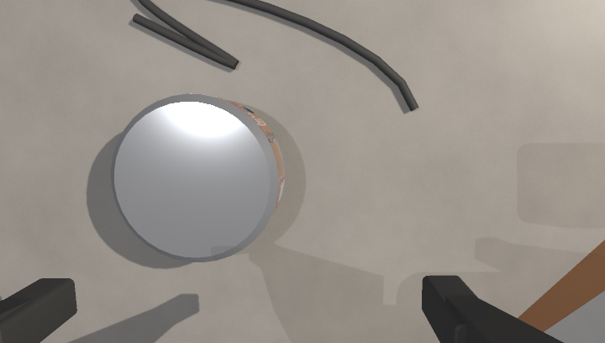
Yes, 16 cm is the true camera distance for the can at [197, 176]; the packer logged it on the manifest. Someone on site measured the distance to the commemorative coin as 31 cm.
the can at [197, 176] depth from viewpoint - 16 cm.
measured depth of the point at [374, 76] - 18 cm.
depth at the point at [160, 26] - 18 cm.
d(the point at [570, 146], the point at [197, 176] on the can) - 18 cm.
